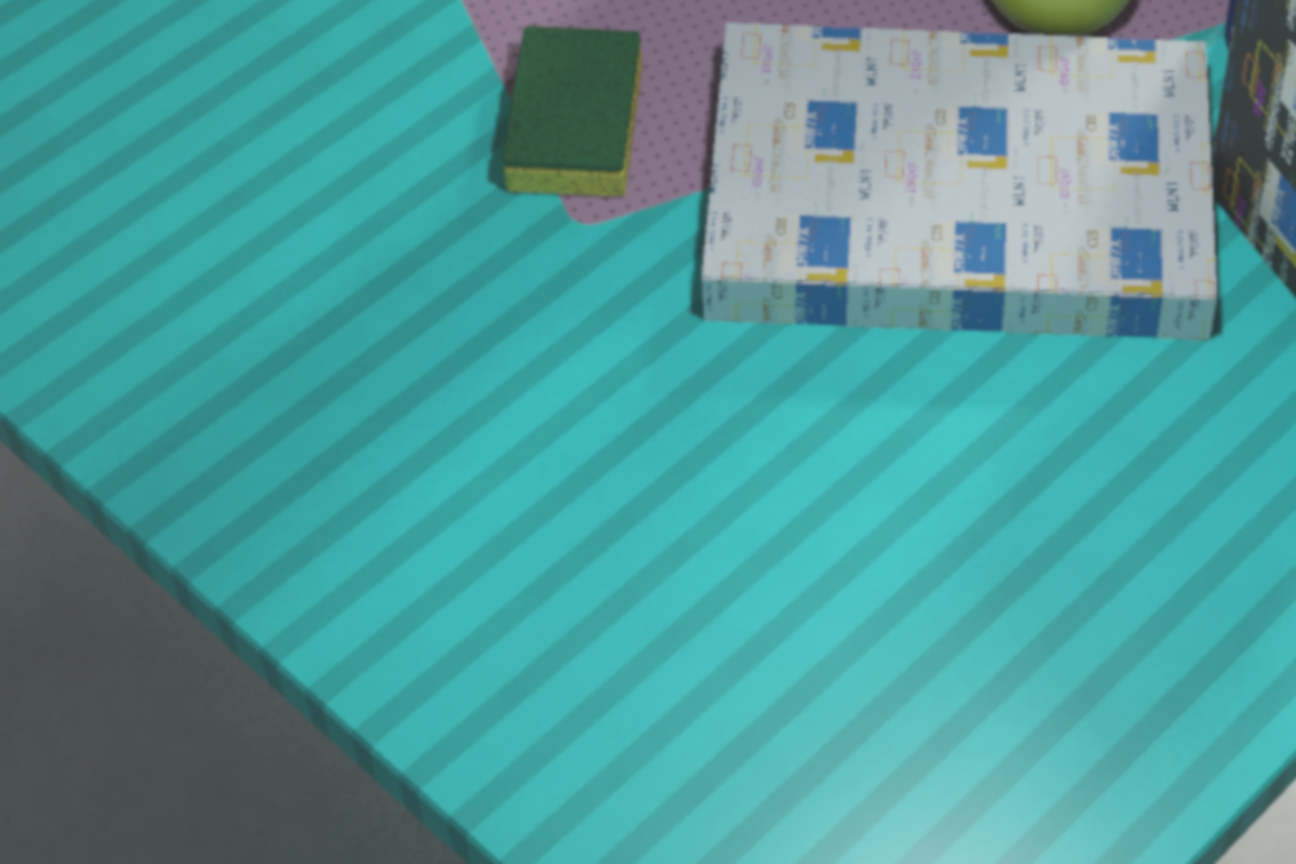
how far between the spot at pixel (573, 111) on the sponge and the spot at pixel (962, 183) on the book ~0.6 ft.
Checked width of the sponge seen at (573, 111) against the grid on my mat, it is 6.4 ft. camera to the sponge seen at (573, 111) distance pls ~4.6 ft.
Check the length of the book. ~0.8 ft.
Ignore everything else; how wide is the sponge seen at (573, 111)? Roughly 0.2 ft. The 6.4 ft figure must have the wrong number or unit.
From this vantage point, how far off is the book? ~4.5 ft.
